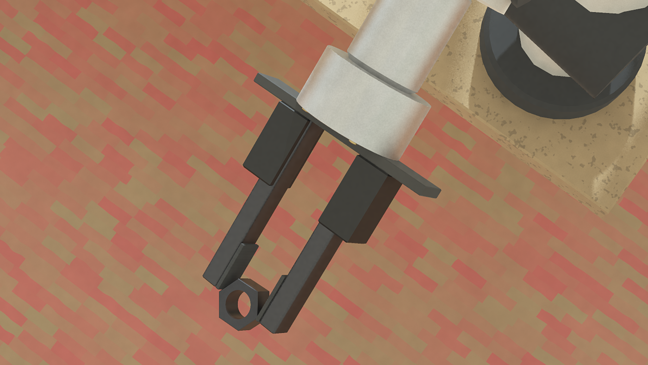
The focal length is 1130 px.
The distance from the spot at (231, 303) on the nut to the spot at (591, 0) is 35.8 centimetres.
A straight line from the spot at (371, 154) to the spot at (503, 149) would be 118.8 centimetres long.
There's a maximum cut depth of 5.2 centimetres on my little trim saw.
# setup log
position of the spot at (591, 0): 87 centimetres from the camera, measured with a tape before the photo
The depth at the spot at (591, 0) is 87 centimetres.
